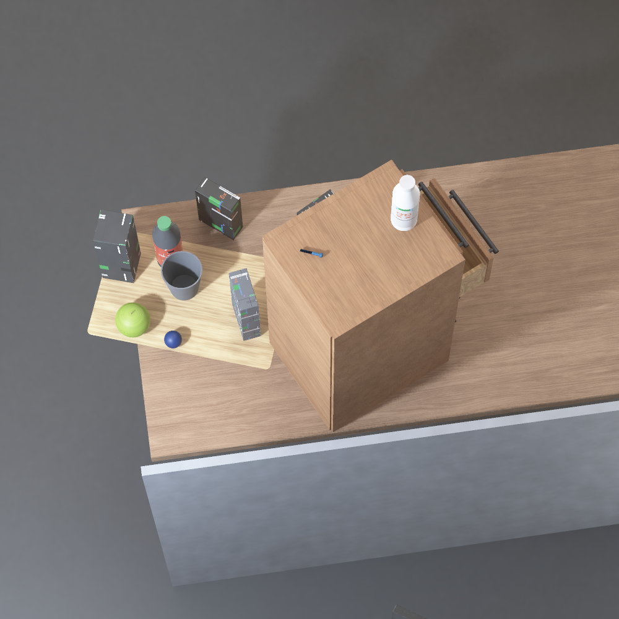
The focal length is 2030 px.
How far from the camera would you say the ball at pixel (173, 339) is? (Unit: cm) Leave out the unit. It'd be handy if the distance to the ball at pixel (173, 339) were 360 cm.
447

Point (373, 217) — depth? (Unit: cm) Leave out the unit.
400

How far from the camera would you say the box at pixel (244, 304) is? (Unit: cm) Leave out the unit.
435

